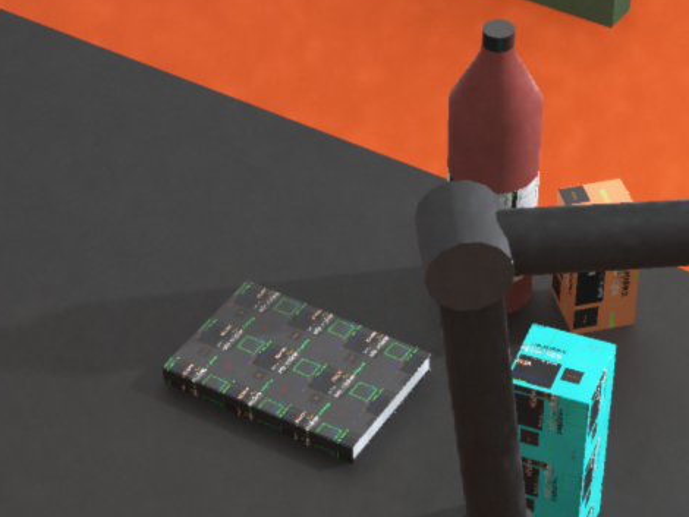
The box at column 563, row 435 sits 155 cm from the camera.
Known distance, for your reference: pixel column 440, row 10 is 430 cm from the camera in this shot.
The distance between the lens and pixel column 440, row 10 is 430 cm.
